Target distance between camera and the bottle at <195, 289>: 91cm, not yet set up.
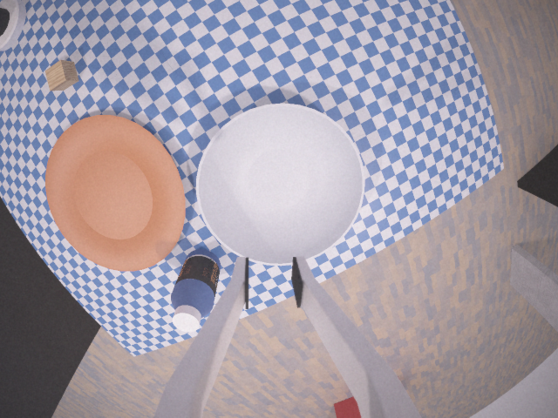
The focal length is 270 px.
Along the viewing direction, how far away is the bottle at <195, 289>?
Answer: 28.7cm
